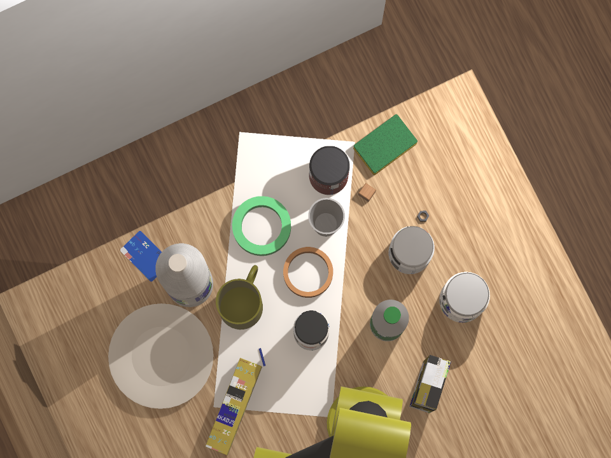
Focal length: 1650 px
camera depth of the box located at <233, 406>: 3.02 m
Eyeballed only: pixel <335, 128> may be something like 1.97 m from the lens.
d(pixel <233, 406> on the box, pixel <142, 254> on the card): 0.34 m
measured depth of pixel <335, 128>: 3.92 m
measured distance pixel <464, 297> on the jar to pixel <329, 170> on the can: 0.34 m
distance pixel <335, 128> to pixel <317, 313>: 1.03 m
